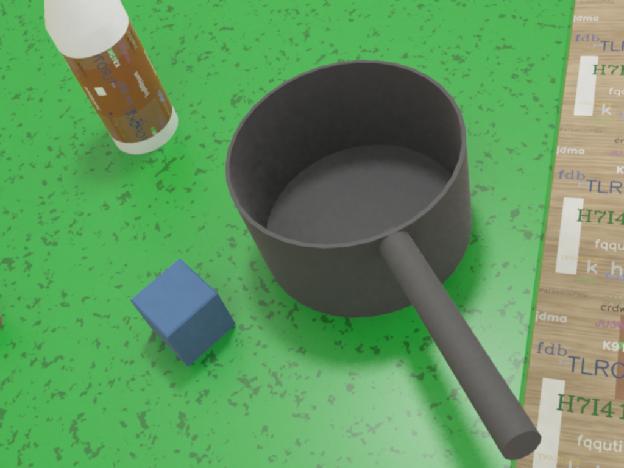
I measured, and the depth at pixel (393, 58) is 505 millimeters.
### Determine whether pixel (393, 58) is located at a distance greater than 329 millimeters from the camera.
Yes.

